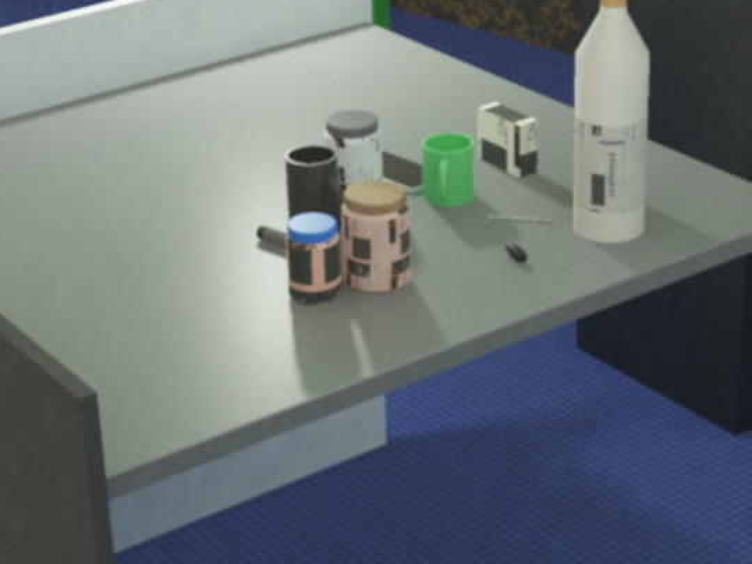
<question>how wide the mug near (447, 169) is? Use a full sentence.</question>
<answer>The width across the mug near (447, 169) works out to 0.06 metres.</answer>
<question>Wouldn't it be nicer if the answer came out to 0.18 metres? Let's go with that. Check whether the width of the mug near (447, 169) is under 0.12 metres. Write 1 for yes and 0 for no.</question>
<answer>1</answer>
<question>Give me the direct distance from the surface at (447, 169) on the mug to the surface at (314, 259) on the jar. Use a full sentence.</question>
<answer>Measured point to point, the surface at (447, 169) on the mug and the surface at (314, 259) on the jar are 0.31 metres apart.</answer>
